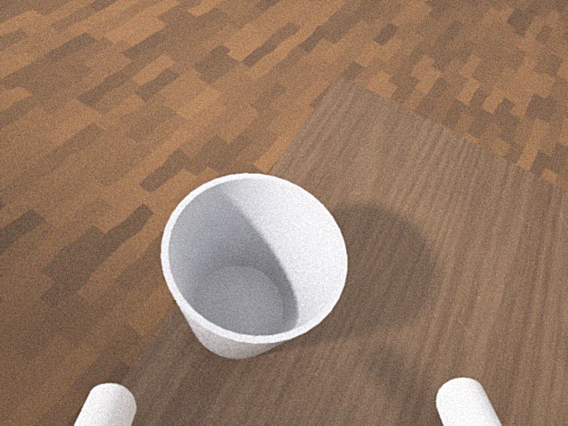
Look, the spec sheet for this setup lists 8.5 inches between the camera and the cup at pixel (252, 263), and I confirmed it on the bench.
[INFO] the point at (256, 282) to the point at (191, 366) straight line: 1.9 inches
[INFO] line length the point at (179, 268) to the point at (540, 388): 7.2 inches
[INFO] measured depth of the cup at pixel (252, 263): 8.5 inches
